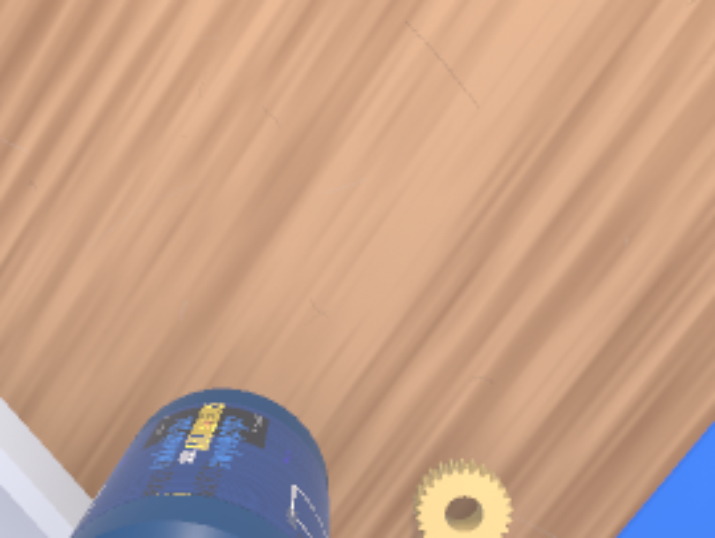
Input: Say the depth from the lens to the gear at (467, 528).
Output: 25.9 centimeters
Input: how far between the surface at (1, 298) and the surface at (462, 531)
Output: 15 centimeters
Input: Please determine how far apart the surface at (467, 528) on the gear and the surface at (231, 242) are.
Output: 10.7 centimeters
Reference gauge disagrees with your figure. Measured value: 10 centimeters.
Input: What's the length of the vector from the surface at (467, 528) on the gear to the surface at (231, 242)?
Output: 10 centimeters
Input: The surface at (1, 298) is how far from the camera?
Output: 23.4 centimeters
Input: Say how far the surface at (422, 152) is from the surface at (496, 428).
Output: 7.7 centimeters
